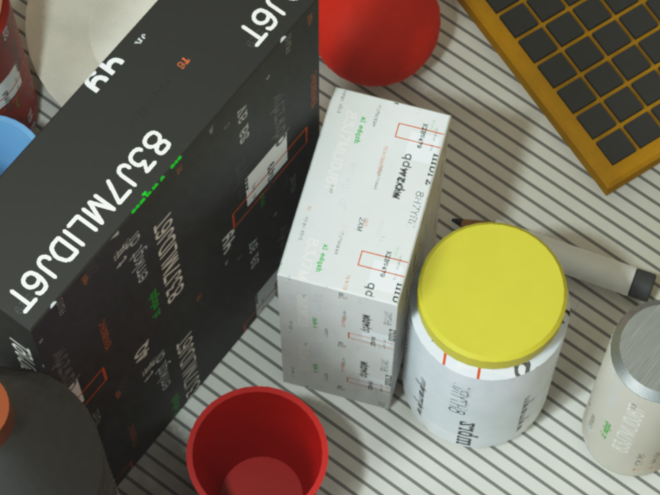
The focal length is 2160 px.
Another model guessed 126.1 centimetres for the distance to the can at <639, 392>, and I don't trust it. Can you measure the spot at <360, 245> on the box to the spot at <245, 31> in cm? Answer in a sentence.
Between the spot at <360, 245> on the box and the spot at <245, 31>, the distance is 14.1 cm.
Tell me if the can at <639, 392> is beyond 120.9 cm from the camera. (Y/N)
N.
